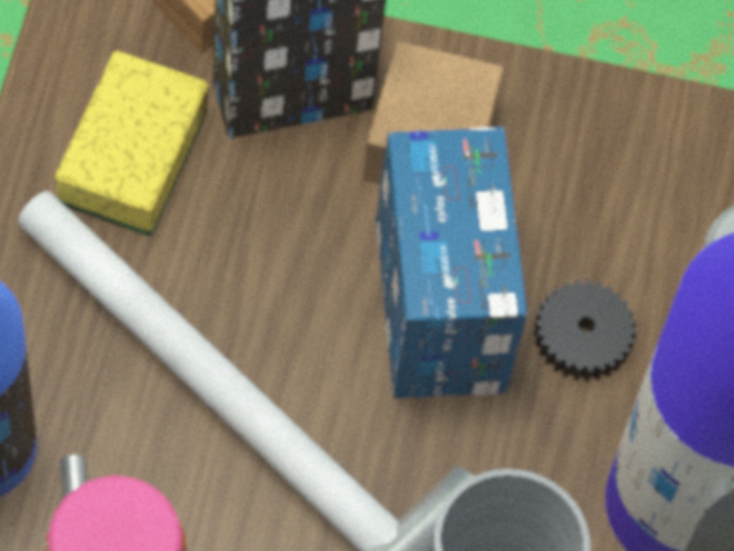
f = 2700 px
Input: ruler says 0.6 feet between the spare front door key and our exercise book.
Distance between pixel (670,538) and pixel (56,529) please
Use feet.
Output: 1 foot
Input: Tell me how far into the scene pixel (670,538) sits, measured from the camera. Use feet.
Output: 4.5 feet
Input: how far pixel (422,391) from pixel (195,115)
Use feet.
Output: 0.7 feet
